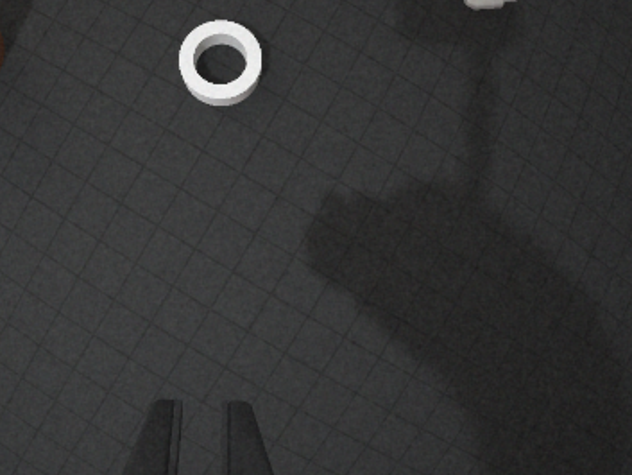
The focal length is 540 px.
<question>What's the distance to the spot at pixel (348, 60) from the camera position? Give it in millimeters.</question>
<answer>327</answer>
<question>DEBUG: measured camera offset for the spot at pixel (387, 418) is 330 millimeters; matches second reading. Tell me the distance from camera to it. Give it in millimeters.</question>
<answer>330</answer>
